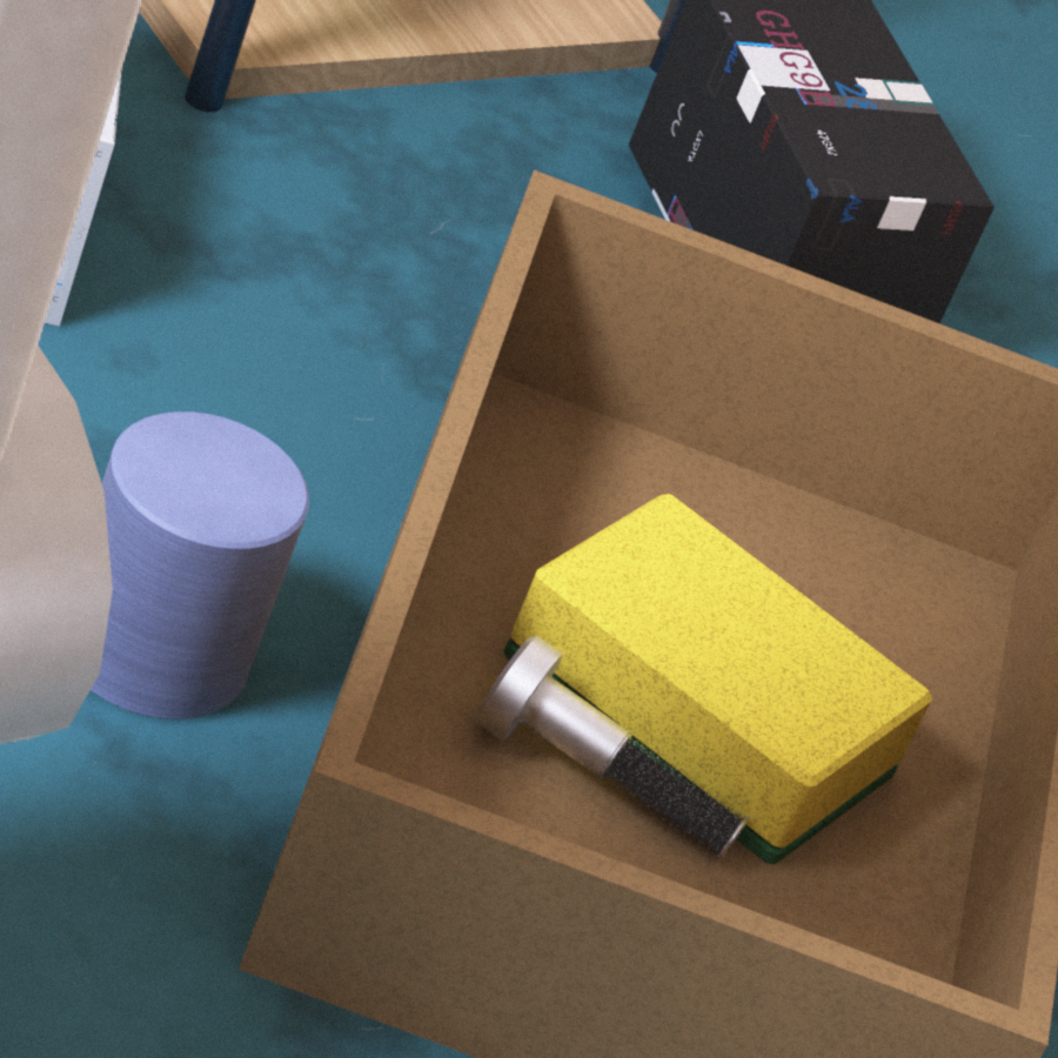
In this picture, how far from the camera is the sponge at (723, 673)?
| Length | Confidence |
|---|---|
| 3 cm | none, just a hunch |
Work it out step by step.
True size ≈ 11.4 cm
Opposite edges: (564, 554), (869, 793)
Size in pixels = √((869 − 564)² + (793 − 554)²) = 387 px
Focal length ≈ 4130 px
Depth = focal length × true size ÷ size in pixels = 4130 × 11.4 ÷ 387 = 121.7 cm
